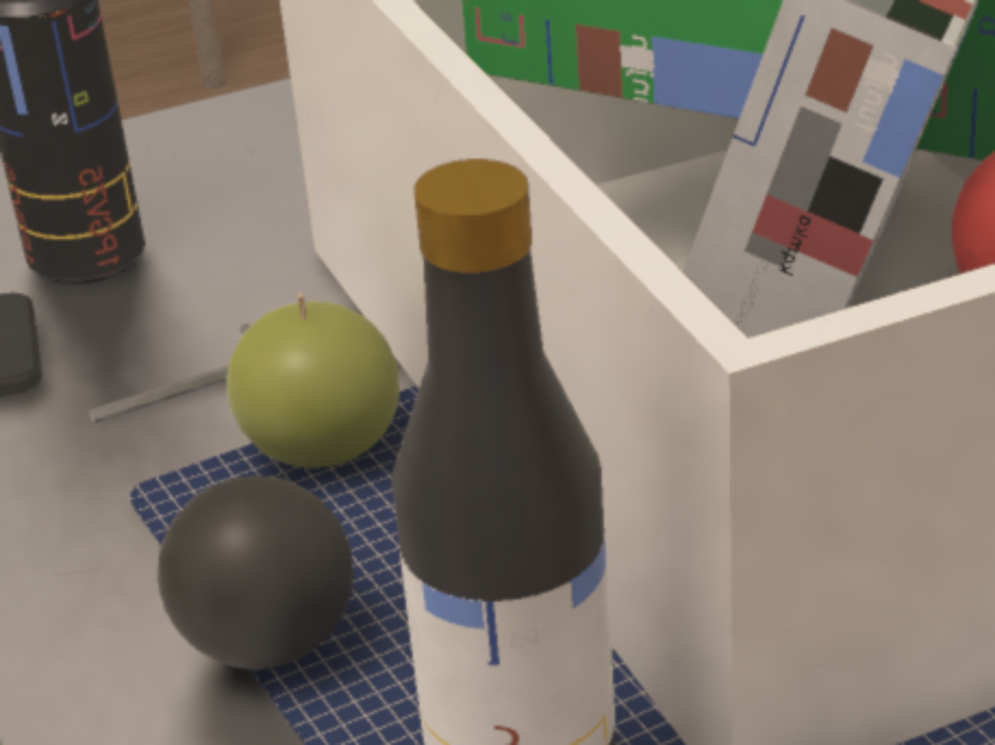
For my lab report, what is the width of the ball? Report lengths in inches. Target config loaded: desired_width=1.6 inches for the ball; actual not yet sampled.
2.6
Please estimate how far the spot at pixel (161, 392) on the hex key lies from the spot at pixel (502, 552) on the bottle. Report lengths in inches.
13.6
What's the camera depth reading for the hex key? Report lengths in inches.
35.9
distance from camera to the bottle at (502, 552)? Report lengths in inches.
24.2
